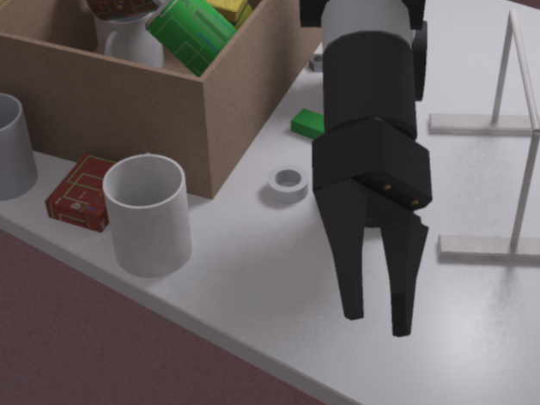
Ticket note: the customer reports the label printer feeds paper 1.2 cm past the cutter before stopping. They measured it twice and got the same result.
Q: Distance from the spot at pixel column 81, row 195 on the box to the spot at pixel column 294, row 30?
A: 36.2 cm
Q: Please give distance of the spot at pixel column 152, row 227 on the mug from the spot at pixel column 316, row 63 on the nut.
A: 43.1 cm
